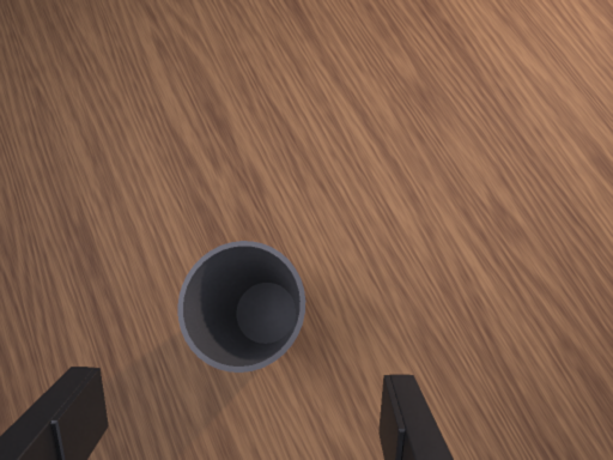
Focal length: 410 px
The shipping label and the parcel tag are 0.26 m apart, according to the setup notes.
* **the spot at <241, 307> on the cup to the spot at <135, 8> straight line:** 0.3 m
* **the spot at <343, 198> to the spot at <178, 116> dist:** 0.16 m
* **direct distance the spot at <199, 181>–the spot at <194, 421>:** 0.18 m
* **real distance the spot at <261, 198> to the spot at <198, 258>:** 0.07 m
